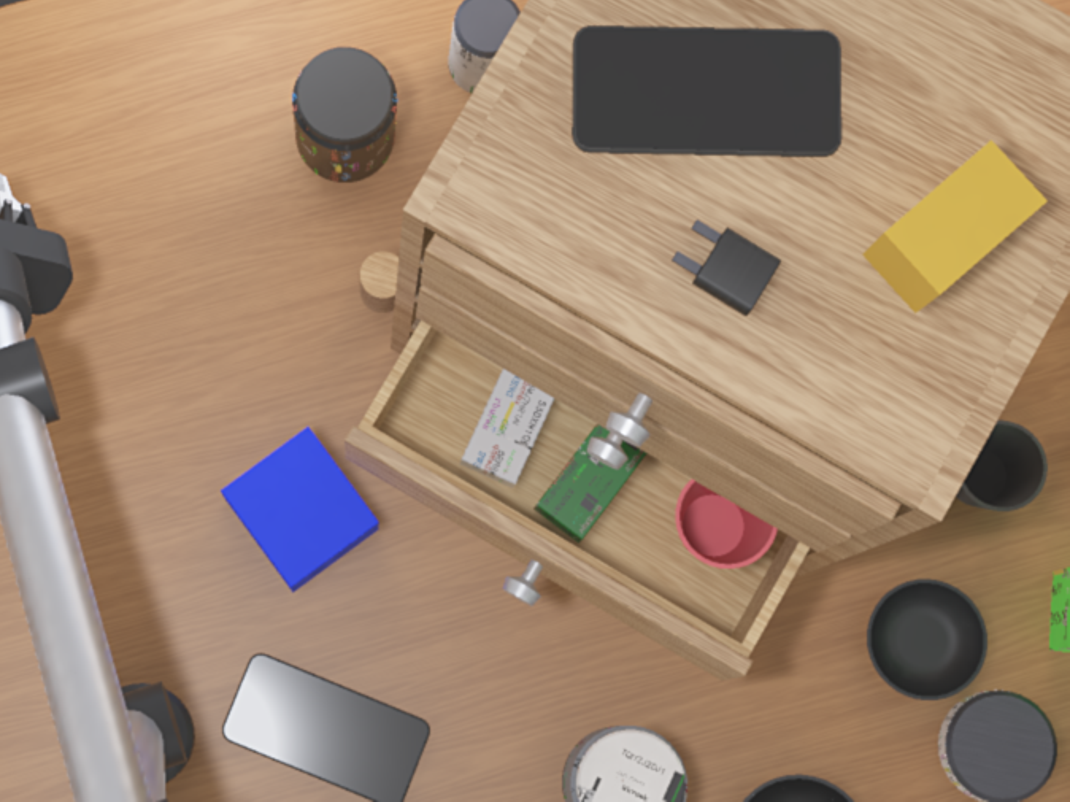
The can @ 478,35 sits 2.21 m from the camera.
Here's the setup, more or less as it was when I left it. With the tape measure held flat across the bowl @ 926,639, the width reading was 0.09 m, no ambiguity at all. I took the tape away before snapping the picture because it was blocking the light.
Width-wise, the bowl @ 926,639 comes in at 0.09 m.
